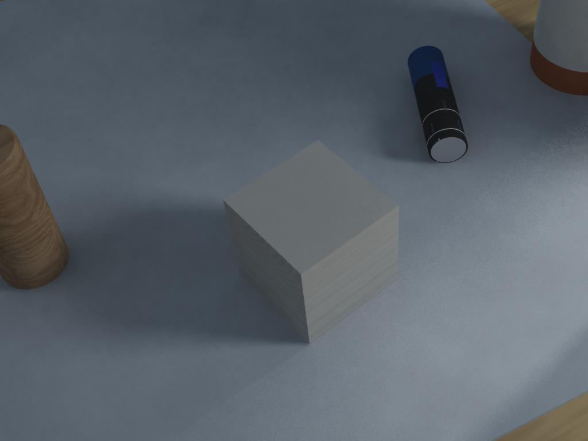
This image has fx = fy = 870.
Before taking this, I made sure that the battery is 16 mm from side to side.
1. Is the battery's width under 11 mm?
no
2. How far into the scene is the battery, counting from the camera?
369 mm
